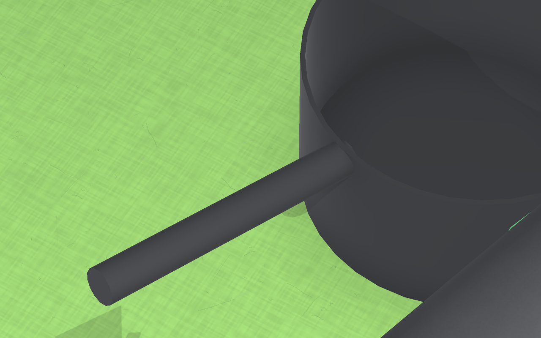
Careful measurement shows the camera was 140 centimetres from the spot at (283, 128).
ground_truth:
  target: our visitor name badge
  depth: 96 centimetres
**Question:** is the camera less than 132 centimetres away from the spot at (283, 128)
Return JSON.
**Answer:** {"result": false}

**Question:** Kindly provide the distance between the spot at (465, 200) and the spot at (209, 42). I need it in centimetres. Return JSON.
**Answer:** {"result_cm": 30}

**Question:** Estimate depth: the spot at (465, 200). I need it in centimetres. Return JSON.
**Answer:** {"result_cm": 122}

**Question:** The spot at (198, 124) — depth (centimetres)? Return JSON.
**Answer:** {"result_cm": 140}

